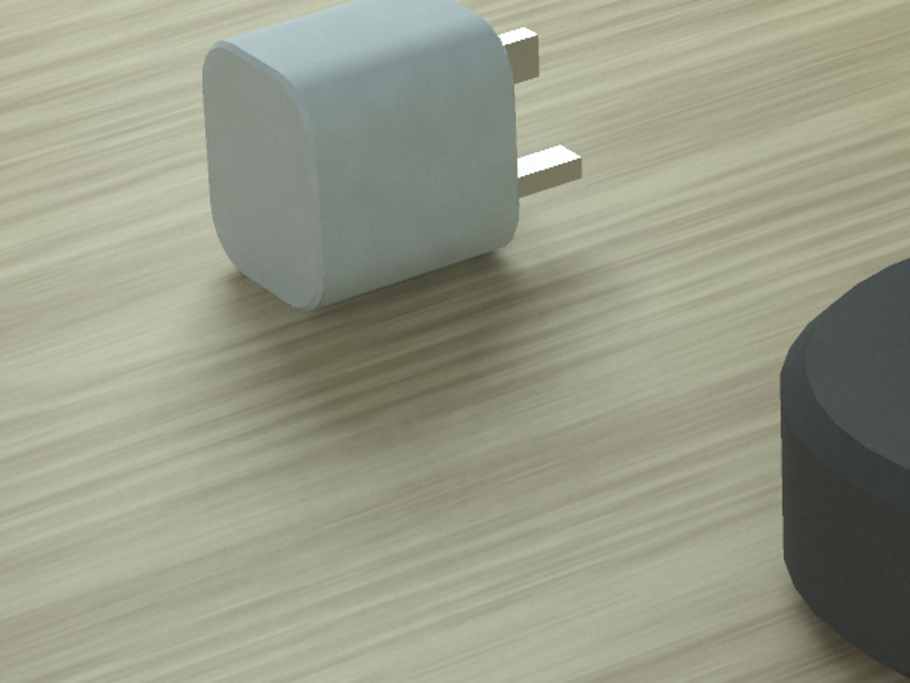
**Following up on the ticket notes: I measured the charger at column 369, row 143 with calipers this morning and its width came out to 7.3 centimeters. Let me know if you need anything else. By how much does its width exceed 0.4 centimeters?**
6.9 centimeters

